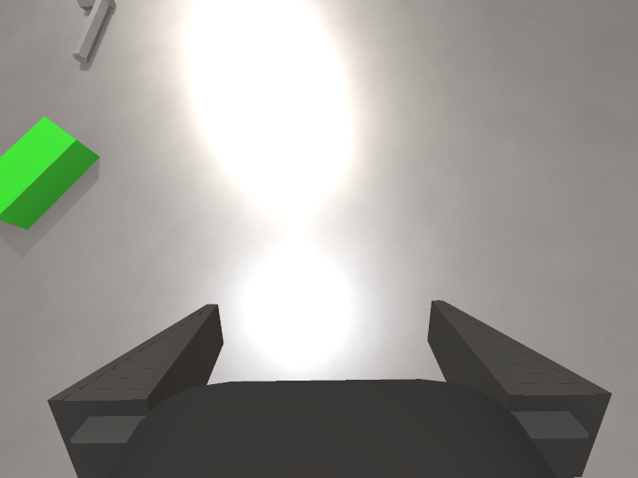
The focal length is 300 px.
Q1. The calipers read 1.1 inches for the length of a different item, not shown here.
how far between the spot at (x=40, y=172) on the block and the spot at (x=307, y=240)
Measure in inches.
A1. about 5.8 inches

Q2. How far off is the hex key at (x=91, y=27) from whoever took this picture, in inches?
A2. about 8.2 inches

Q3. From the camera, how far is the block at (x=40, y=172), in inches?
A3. about 6.3 inches

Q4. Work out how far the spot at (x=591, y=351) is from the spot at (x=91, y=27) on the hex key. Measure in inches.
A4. about 13.2 inches

